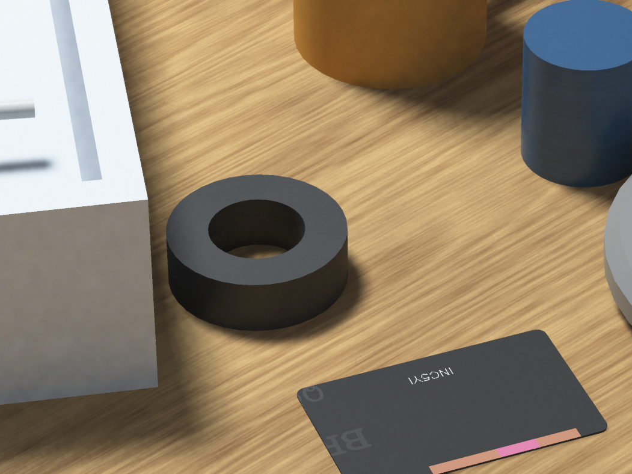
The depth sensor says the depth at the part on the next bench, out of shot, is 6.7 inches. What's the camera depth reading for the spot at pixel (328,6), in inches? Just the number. 50
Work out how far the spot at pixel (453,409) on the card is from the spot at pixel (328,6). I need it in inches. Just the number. 7.5
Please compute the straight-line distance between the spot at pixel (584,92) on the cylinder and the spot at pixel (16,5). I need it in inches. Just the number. 9.1
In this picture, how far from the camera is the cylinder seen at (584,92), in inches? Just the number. 47.6
